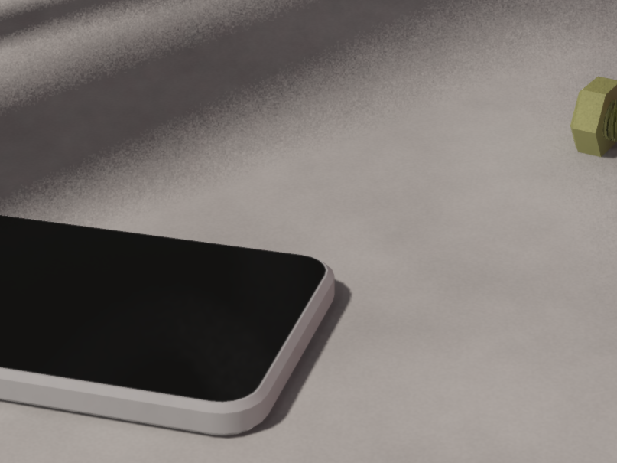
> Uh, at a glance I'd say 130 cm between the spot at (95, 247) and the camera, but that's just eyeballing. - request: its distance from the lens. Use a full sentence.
The spot at (95, 247) is at a depth of 40.3 cm.
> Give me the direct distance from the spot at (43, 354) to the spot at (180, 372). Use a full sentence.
The Euclidean distance from the spot at (43, 354) to the spot at (180, 372) measures 3.1 cm.
